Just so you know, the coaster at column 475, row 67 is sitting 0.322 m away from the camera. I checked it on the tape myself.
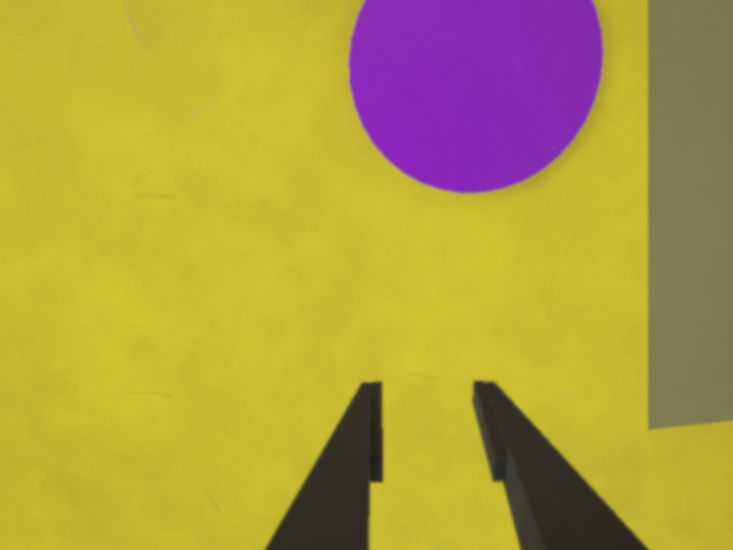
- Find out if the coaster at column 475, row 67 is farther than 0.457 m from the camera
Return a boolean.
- false
